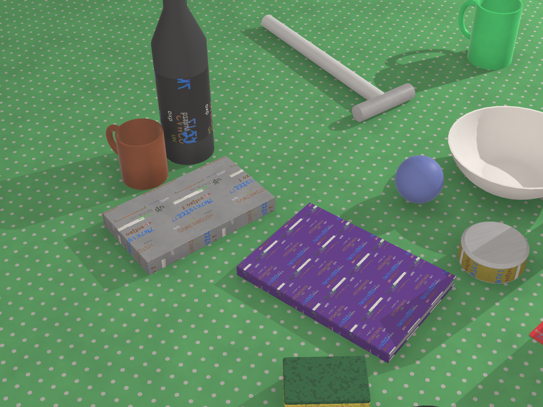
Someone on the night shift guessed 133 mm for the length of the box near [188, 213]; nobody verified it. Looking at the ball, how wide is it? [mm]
~65 mm.

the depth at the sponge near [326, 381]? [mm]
~870 mm.

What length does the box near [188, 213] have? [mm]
~206 mm.

